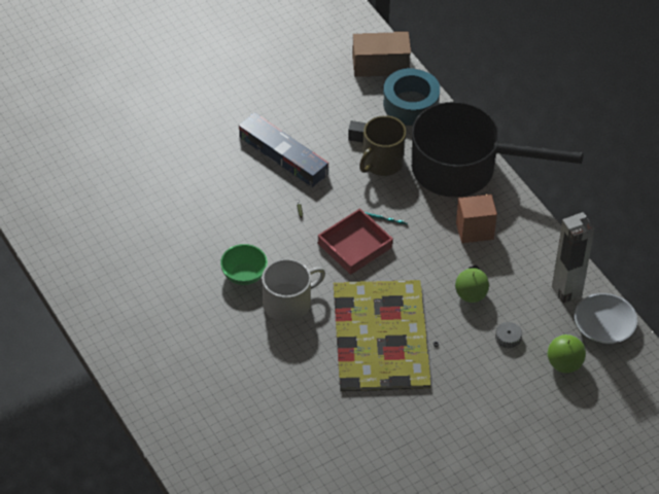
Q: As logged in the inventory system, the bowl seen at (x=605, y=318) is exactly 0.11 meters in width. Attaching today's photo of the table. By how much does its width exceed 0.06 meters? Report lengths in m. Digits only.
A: 0.05
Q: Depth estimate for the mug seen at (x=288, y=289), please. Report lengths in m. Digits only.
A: 3.58
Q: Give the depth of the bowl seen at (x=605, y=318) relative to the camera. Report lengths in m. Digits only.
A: 3.55
